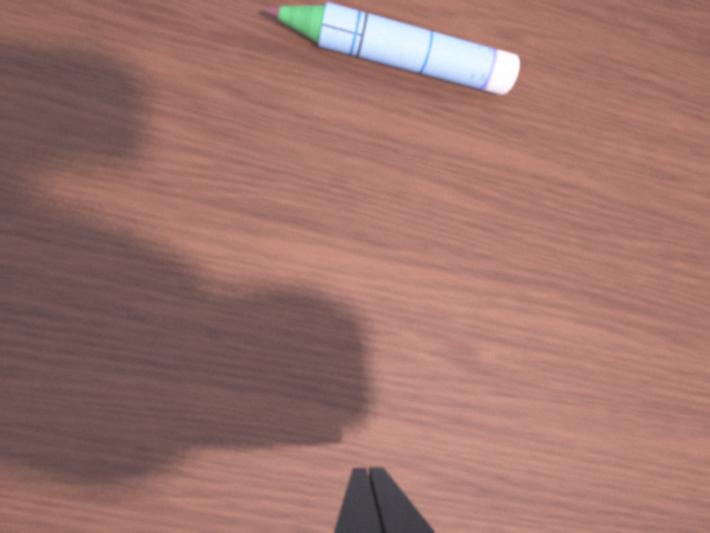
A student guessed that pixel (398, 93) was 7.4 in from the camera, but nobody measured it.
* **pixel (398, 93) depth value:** 8 in.
